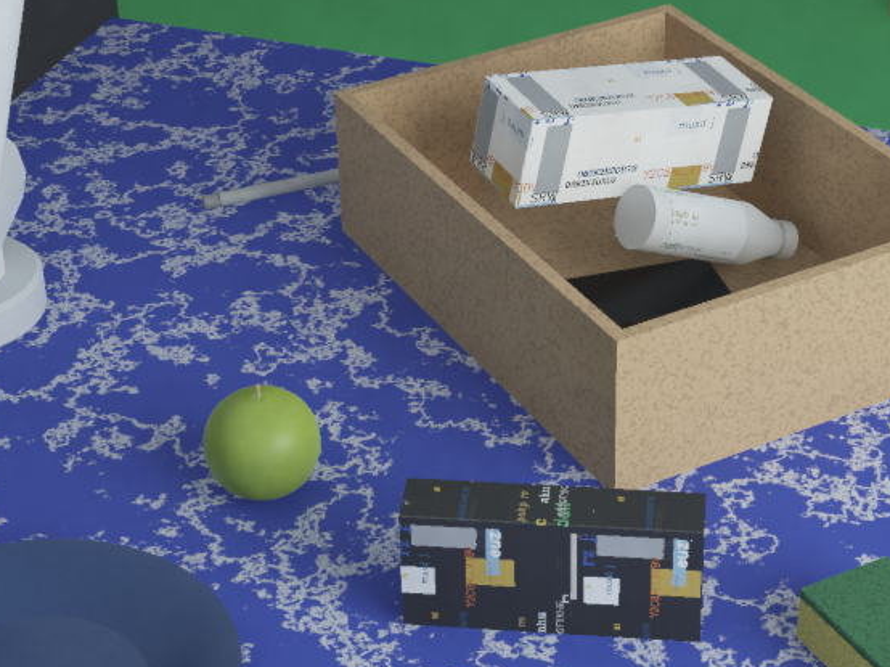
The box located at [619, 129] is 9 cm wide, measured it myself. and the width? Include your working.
Real span: about 9.0 cm (as stated)
There's nothing to calculate: the width is 9.0 cm.
